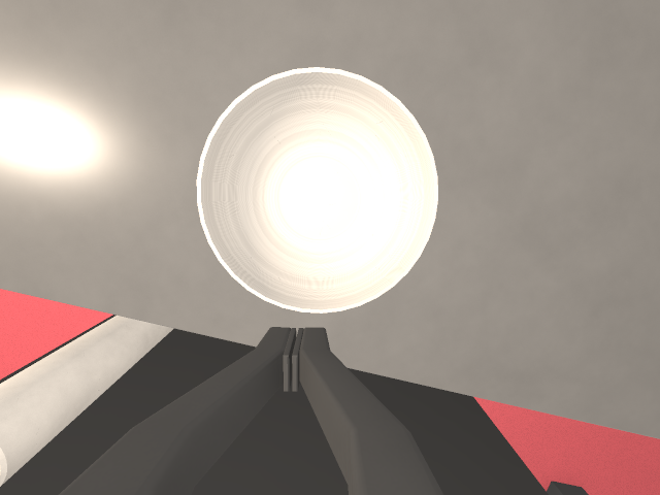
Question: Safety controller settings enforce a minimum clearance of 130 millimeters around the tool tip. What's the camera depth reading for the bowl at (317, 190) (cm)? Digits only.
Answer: 25.1

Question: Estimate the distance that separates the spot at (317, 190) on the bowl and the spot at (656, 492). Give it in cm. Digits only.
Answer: 218.1

